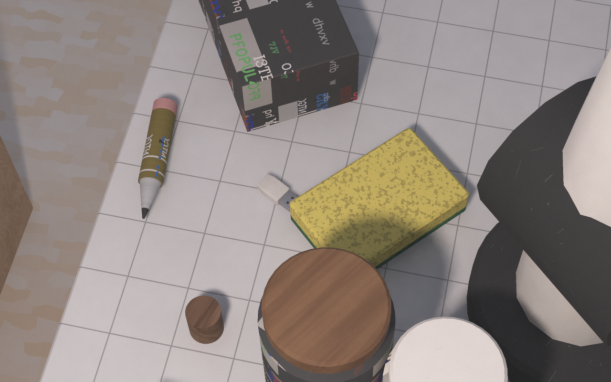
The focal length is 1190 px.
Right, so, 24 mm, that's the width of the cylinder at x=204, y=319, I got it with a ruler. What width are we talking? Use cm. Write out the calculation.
True size = 2.4 cm (your figure)
Answer: 2.4 cm
